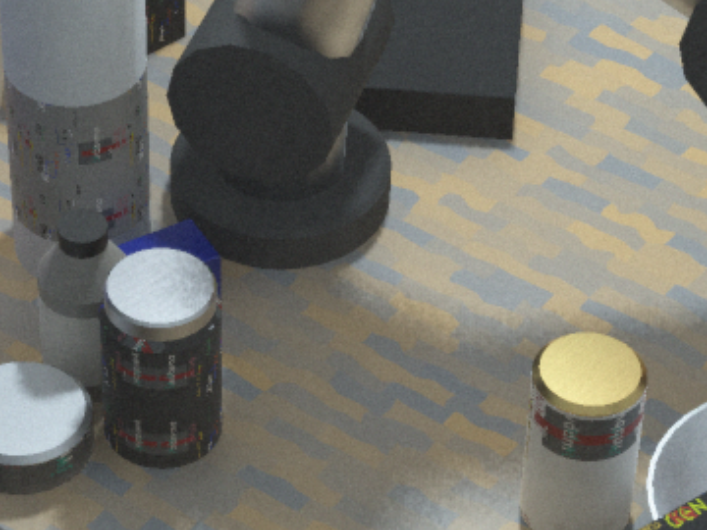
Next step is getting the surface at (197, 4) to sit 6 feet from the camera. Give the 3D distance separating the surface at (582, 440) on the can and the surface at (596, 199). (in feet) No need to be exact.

Approximately 1 foot

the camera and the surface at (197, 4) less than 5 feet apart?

No

